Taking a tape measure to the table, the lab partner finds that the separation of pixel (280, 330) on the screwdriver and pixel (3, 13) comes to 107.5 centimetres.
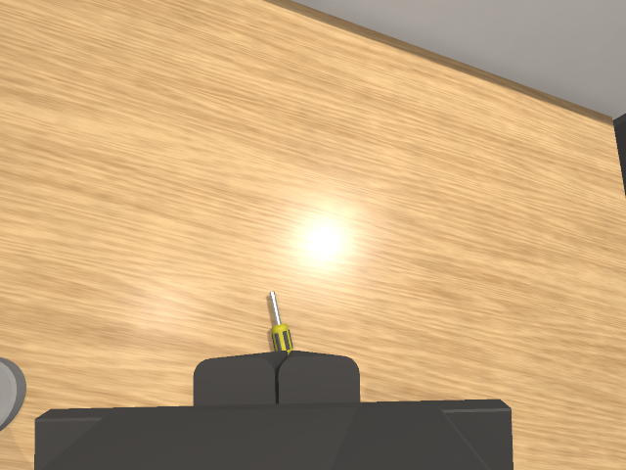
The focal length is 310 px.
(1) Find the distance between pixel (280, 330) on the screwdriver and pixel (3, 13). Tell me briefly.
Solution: The Euclidean distance from pixel (280, 330) on the screwdriver to pixel (3, 13) measures 107.5 centimetres.
